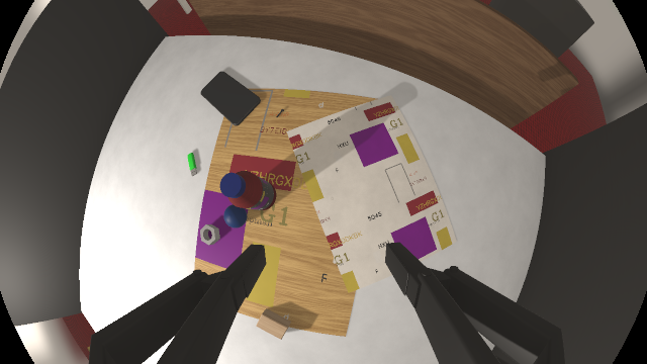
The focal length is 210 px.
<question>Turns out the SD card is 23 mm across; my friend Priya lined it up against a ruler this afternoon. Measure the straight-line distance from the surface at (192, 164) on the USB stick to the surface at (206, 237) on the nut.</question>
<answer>145 mm</answer>
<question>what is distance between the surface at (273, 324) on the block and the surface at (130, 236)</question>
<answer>408 mm</answer>
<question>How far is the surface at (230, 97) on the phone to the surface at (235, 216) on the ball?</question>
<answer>244 mm</answer>
